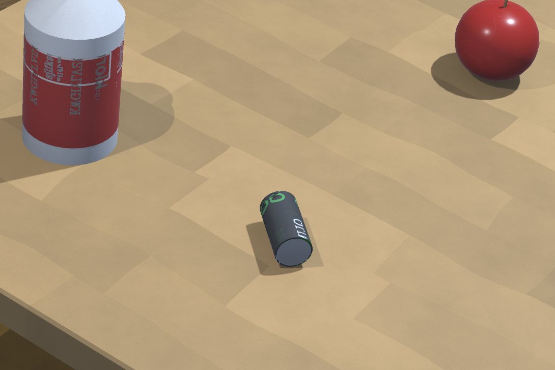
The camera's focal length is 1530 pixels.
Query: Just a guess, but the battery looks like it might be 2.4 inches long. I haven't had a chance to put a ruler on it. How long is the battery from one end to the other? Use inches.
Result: The true length of the battery, not its pixel size, is 2.2 inches.
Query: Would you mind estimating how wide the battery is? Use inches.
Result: For the battery, the width is 1 inch.
